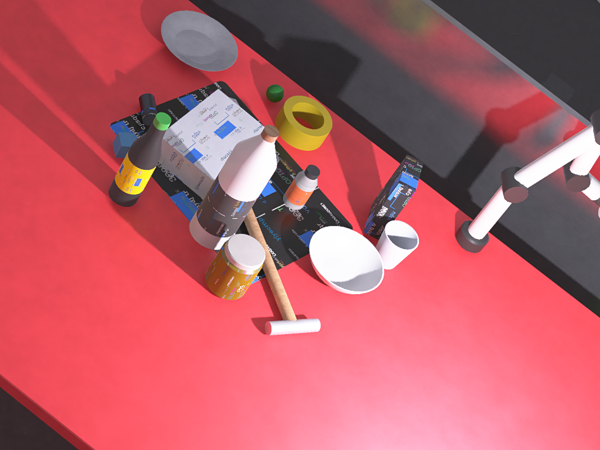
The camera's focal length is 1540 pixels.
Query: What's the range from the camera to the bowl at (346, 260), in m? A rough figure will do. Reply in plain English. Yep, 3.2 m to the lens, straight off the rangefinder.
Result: The depth is 3.2 m.
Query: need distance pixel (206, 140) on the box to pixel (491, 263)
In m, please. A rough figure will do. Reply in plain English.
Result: I get 0.7 m.
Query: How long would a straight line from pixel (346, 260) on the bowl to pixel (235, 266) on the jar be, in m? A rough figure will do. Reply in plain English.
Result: 0.3 m
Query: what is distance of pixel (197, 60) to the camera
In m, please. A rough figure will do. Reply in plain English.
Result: The camera is 3.4 m from pixel (197, 60).
